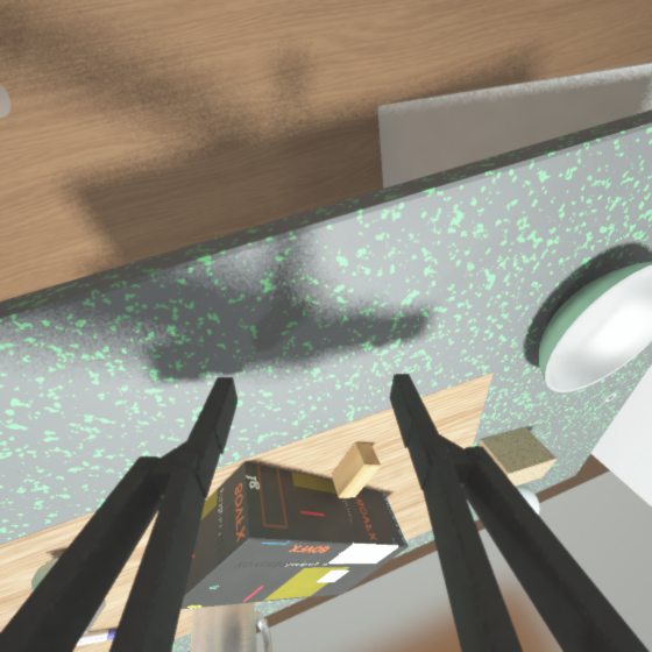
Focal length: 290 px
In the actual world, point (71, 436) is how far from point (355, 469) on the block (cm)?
19.6 cm

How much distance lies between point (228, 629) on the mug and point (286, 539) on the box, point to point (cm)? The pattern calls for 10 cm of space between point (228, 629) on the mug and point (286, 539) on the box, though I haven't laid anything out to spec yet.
21.6 cm

